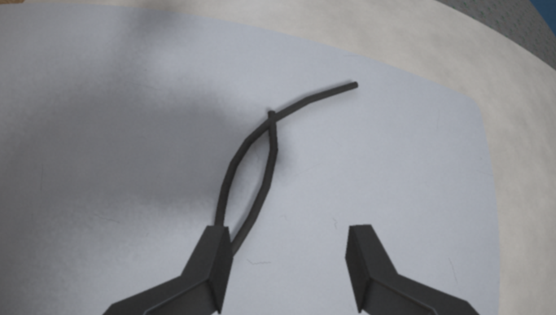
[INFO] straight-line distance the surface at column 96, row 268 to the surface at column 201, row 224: 7.3cm
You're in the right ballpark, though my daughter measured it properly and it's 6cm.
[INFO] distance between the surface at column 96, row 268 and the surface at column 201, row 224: 6cm
